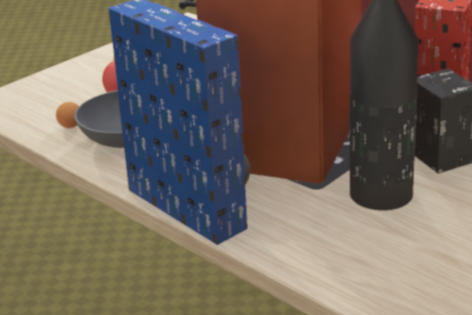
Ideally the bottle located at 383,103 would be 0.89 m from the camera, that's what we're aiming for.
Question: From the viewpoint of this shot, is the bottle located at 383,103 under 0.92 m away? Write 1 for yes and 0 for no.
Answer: 0

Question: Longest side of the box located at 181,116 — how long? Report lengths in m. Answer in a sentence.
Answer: Along its longest axis, the box located at 181,116 measures 0.29 m.

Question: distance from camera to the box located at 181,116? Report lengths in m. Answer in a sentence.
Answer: Along the camera's viewing axis, the box located at 181,116 is 1.26 m out.

